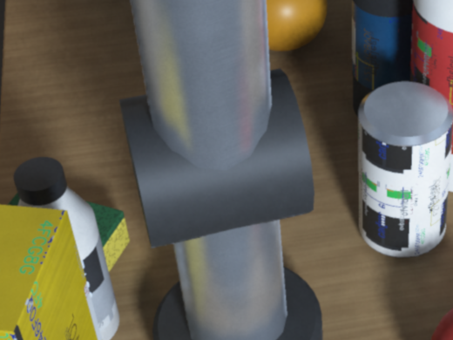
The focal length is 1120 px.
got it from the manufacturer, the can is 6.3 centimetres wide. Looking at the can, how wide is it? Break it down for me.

Physical span ≈ 6.3 cm (your figure)
So the width is 6.3 cm.
